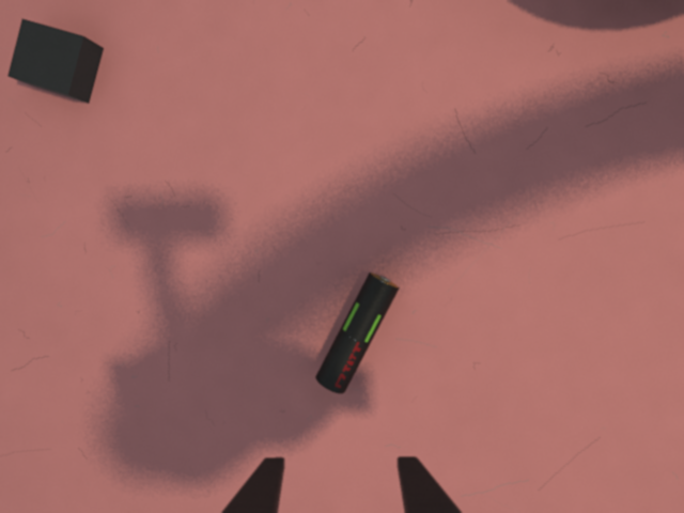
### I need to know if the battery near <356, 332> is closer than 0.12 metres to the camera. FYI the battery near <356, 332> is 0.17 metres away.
no

